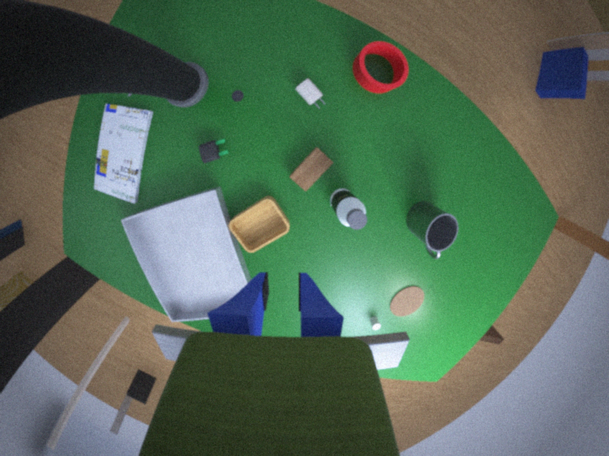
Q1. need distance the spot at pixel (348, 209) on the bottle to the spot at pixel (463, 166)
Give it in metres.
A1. Roughly 0.325 m in a straight line.

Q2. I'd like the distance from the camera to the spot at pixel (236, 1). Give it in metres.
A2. Somewhere near 0.304 m.

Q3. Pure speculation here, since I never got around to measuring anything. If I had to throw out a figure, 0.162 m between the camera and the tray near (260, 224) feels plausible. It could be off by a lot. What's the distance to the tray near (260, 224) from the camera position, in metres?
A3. About 0.472 m from the camera.

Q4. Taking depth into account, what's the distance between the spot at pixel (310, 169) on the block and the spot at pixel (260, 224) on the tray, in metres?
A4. I get 0.15 m.

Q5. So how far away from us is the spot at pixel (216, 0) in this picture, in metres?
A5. Roughly 0.298 m from the viewpoint.

